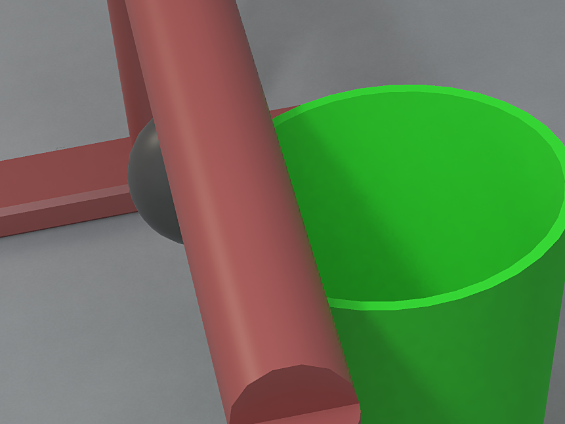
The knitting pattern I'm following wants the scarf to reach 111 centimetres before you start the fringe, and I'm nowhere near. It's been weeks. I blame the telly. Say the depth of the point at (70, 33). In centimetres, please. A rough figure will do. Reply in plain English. The depth at the point at (70, 33) is 94 centimetres.
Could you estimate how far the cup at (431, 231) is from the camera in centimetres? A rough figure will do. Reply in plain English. The depth of the cup at (431, 231) is 66 centimetres.
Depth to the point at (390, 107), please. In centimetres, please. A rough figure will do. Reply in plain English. Seen from the camera, the point at (390, 107) lies at a depth of 64 centimetres.
